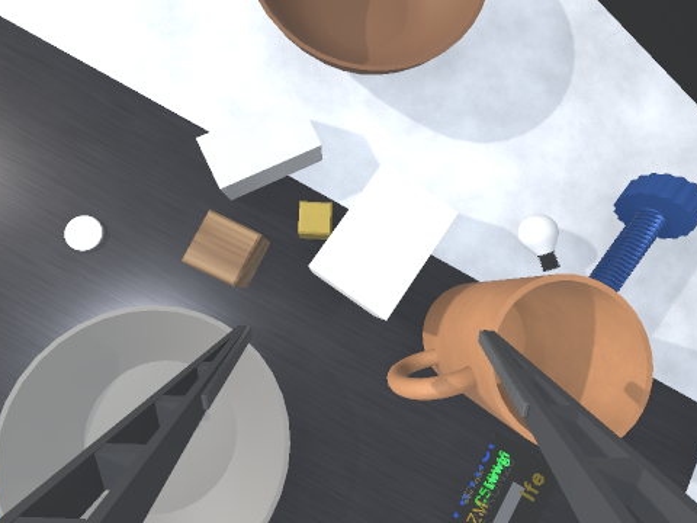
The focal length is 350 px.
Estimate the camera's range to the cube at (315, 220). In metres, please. 0.229 m
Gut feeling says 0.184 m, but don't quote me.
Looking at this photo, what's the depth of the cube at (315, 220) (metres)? 0.229 m
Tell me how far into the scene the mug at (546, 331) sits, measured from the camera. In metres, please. 0.222 m
